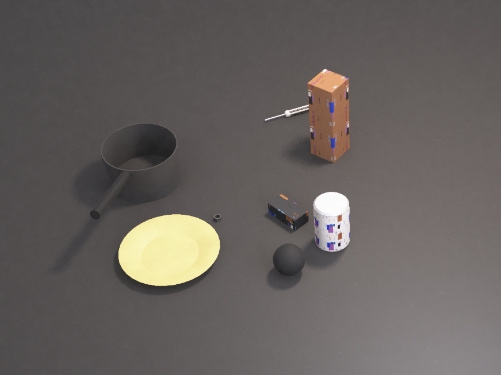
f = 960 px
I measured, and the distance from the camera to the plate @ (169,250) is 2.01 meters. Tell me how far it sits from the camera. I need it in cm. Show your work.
Depth = 201.0 cm, as given
So the depth is 201.0 cm.
